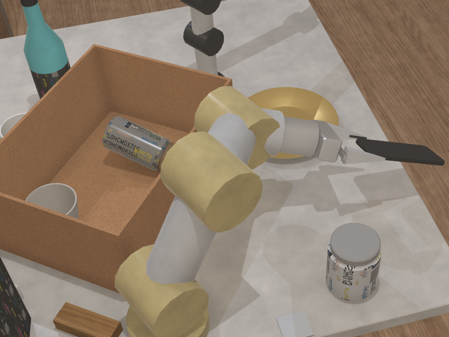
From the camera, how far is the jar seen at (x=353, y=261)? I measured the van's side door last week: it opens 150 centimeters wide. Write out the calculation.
Physical span ~ 13.0 cm
Edge pixels: (351, 300), (356, 223)
Span in pixels = sqrt((356 - 351)**2 + (300 - 223)**2) = 77 px
Focal length ~ 700 px
Depth = focal length * physical span / span in pixels = 700 * 13.0 / 77 = 118.2 cm
